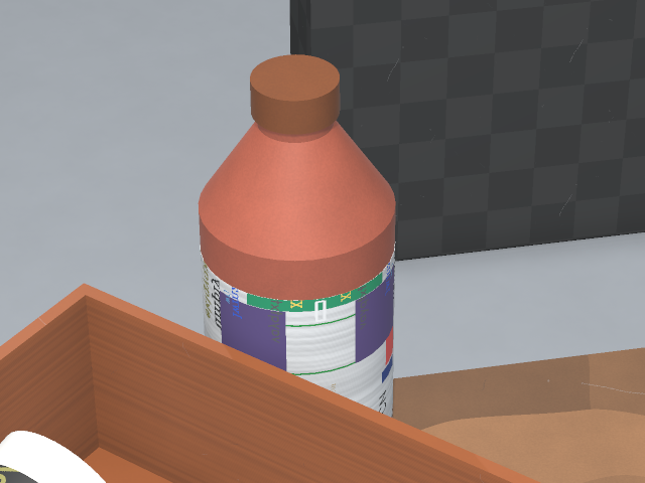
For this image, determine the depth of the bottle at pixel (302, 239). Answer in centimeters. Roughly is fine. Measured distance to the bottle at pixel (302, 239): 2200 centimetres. That 2200 centimetres doesn't fit this picture. I'd estimate 72 centimetres.
